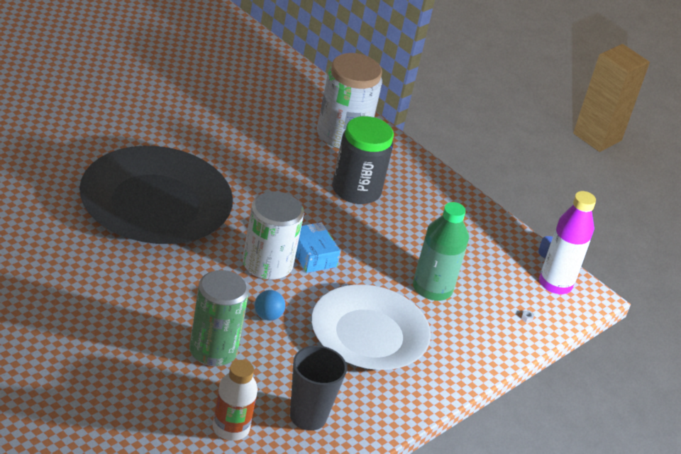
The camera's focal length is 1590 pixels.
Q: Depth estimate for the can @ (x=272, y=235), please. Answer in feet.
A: 7.3 feet
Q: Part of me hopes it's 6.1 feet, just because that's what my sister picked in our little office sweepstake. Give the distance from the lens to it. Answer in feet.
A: 7.3 feet
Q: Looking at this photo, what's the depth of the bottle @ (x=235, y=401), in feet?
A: 6.6 feet
